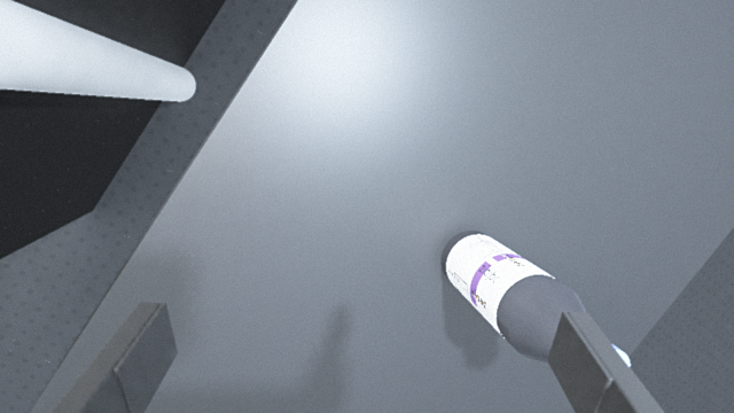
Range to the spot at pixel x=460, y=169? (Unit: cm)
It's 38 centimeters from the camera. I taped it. 38
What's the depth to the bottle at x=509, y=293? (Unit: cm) 28.7
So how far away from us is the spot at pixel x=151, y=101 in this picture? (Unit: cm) 98.6
